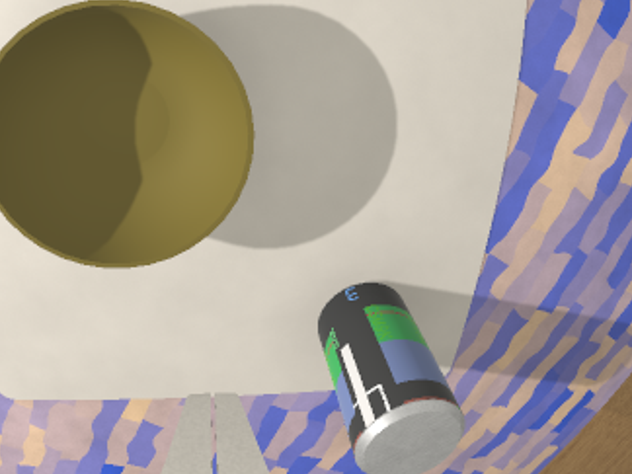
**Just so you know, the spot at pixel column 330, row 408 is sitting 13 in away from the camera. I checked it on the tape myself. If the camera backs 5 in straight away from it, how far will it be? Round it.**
18 in

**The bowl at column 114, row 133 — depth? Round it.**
9 in

